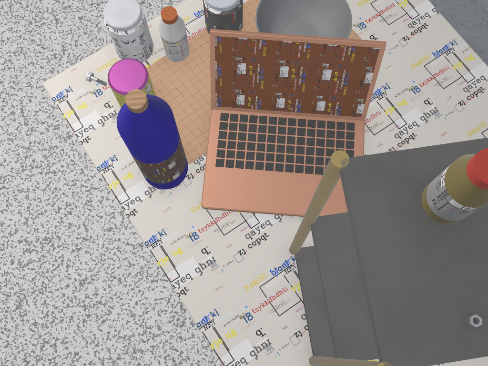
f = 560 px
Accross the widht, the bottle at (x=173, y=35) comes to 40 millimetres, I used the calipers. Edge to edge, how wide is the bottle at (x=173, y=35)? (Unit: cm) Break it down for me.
True span ≈ 4.0 cm (as stated)
There's nothing to calculate: the width is 4.0 cm.
